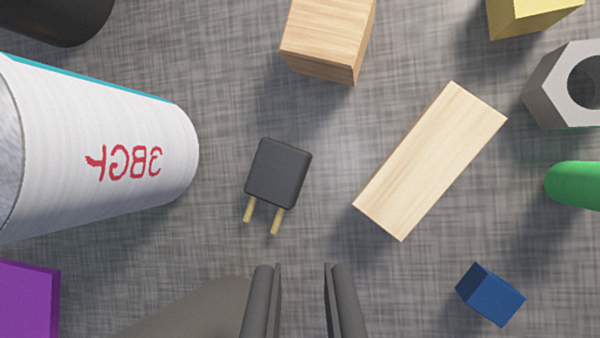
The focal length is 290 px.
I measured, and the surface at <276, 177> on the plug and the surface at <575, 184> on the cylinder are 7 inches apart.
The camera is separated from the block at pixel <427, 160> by 7 inches.
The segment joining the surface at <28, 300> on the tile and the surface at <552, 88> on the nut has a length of 18 inches.
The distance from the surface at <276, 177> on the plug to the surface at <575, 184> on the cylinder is 7 inches.
